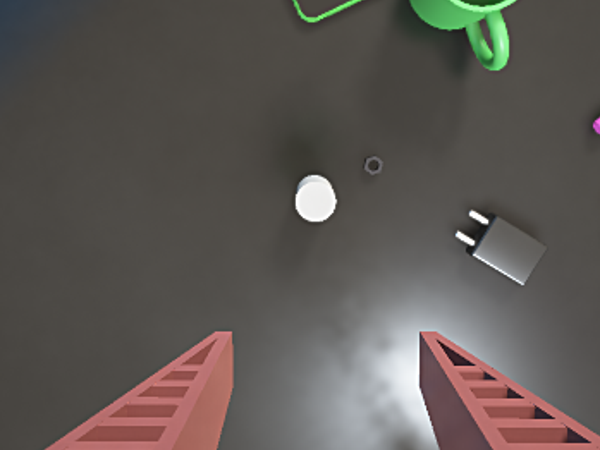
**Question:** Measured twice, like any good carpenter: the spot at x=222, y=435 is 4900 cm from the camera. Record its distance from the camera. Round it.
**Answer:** It looks closer to 47 cm, so I'd double-check that 4900 cm.

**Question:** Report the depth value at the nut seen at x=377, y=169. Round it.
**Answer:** about 42 cm

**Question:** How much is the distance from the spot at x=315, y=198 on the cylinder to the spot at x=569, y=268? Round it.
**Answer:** about 21 cm

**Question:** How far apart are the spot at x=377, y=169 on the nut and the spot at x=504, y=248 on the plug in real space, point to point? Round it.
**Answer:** about 11 cm

